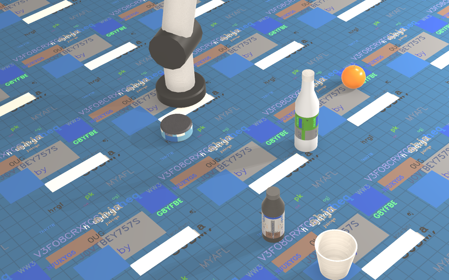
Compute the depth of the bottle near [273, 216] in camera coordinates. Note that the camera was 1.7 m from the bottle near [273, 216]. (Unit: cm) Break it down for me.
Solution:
Distance ≈ 170.0 cm (from the question)
Answer: 170.0 cm
